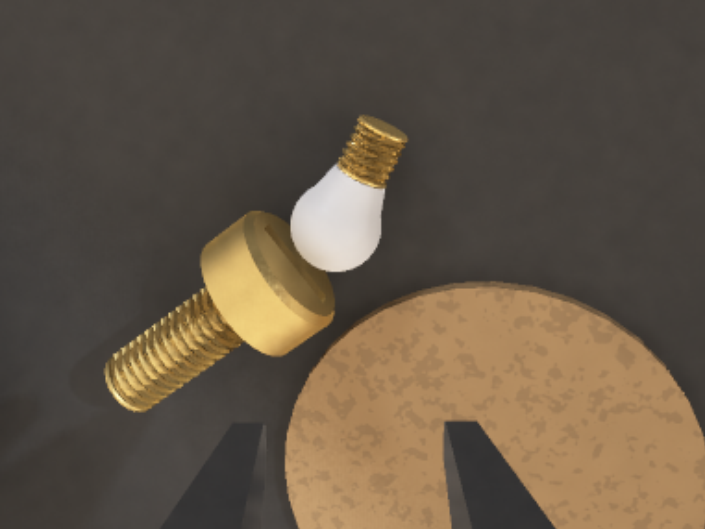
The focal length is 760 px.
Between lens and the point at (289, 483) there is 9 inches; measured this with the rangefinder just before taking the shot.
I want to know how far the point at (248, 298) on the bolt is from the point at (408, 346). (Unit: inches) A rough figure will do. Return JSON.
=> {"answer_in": 2}
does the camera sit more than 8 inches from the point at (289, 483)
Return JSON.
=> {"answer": true}
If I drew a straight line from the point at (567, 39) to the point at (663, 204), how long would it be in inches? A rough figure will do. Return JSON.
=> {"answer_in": 2}
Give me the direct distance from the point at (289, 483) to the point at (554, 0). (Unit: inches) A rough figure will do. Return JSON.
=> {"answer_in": 6}
